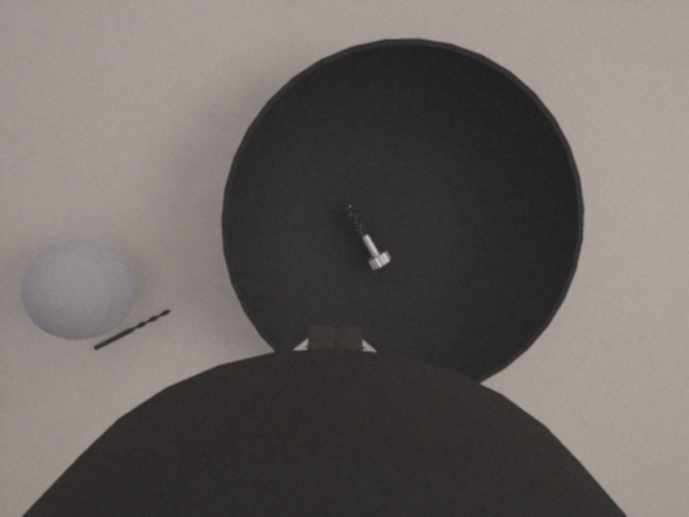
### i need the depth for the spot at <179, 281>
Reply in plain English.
I'd say 29 cm.

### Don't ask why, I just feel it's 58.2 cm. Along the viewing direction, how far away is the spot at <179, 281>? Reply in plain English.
29 cm or so.

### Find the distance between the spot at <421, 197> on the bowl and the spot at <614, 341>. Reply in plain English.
Roughly 16 cm in a straight line.

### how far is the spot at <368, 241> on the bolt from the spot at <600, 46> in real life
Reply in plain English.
~18.1 cm

